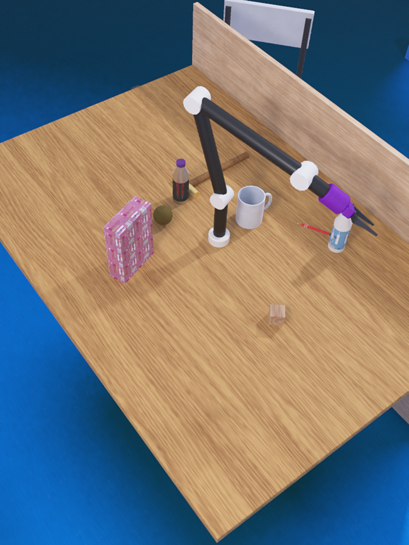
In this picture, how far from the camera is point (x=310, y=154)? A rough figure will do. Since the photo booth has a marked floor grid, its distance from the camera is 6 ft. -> 6 ft.
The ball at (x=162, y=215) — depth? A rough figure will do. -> 5 ft.
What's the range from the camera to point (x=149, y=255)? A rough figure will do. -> 5 ft.
